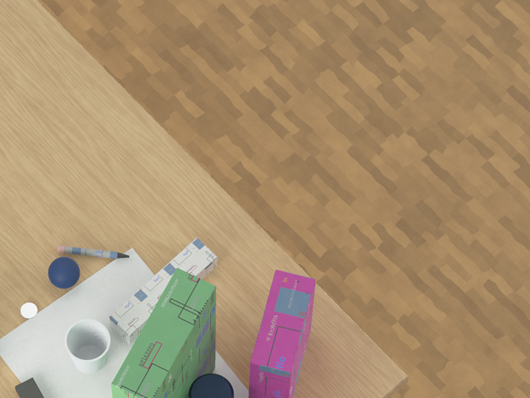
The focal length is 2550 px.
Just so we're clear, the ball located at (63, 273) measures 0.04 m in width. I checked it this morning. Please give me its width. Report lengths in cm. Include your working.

Physical span ~ 4.0 cm (from the question)
No estimate is needed, so the answer is 4.0 cm.
